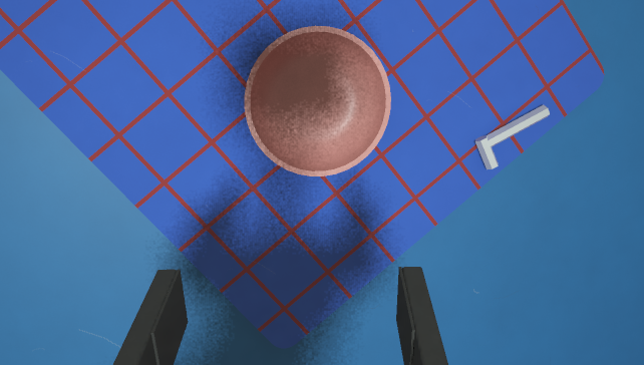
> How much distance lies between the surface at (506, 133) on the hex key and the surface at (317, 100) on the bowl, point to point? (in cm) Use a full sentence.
A straight line from the surface at (506, 133) on the hex key to the surface at (317, 100) on the bowl would be 12cm long.
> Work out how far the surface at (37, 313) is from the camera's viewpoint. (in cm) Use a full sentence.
Measured from the camera, the surface at (37, 313) is 34cm away.
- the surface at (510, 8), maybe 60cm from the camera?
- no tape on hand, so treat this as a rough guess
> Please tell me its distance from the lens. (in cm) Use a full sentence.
Seen from the camera, the surface at (510, 8) lies at a depth of 35cm.
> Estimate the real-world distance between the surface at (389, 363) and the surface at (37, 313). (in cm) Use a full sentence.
The surface at (389, 363) and the surface at (37, 313) are 22cm apart.
